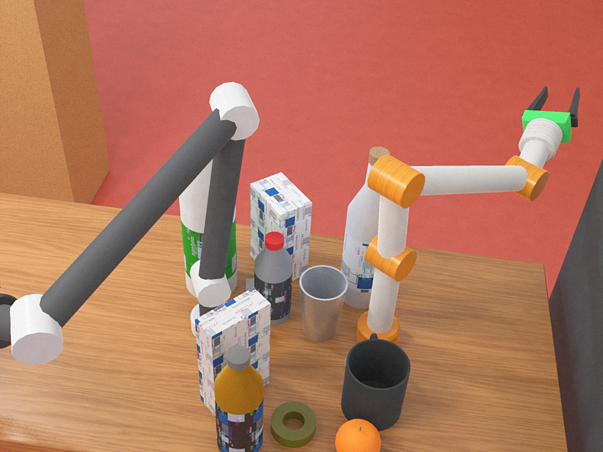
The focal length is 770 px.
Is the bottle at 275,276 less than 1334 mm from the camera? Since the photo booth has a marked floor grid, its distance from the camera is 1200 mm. yep
